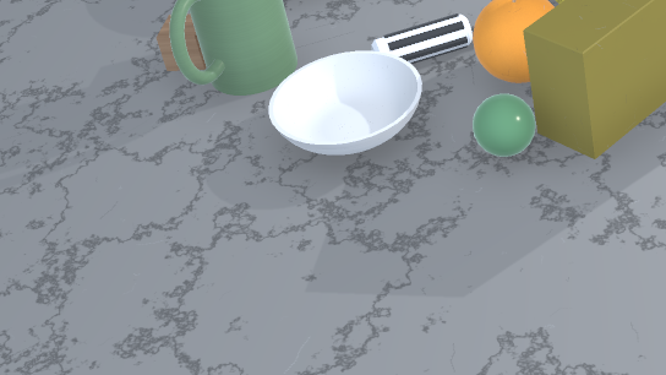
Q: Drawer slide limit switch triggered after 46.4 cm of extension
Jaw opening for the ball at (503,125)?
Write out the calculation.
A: Depth ≈ 88.7 cm
Edges: (482, 102), (525, 146)
Size in the image = √((525 - 482)² + (146 - 102)²) = 62 px
Focal length ≈ 1420 px
Real size = depth · size in the image / focal length = 88.7 · 62 / 1420 = 3.9 cm
